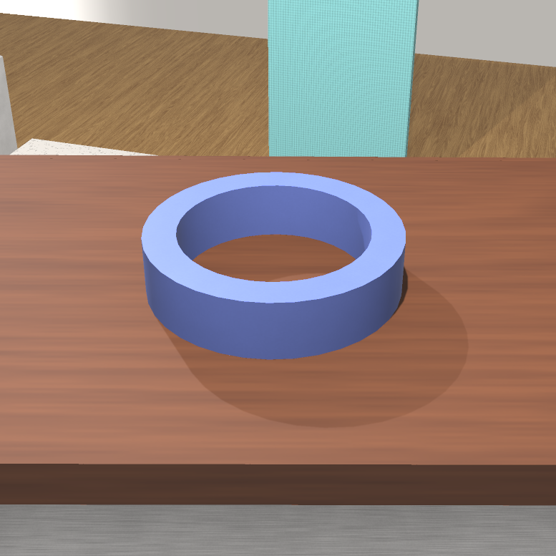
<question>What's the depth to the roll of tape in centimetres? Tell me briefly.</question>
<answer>About 30.1 cm from the camera.</answer>
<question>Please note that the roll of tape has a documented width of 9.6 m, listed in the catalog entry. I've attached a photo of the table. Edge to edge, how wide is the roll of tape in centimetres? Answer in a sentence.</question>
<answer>9.6 m can't be right. It looks like about 9.6 cm.</answer>
